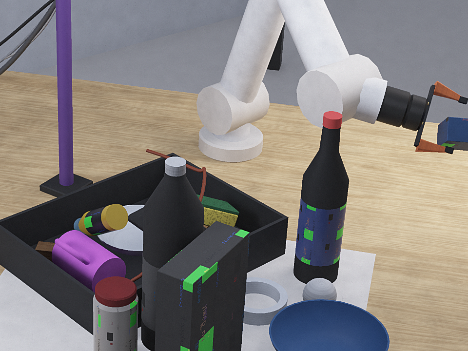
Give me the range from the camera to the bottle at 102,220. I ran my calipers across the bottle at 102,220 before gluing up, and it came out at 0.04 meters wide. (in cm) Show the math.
True size ≈ 4.0 cm (as stated)
Edge pixels: (97, 209), (104, 233)
Apparent size = √((104 − 97)² + (233 − 209)²) = 25 px
Focal length ≈ 1130 px
Depth = focal length × true size / apparent size = 1130 × 4.0 / 25 = 180.8 cm
